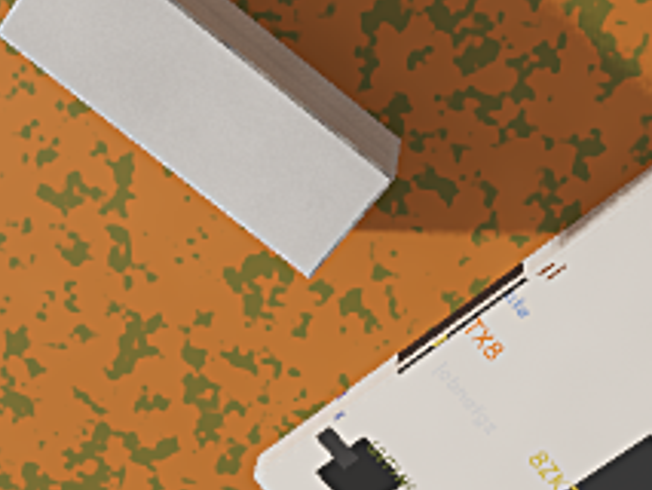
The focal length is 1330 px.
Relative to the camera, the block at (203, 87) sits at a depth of 29.3 cm.
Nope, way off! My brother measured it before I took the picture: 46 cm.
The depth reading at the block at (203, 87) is 46 cm.
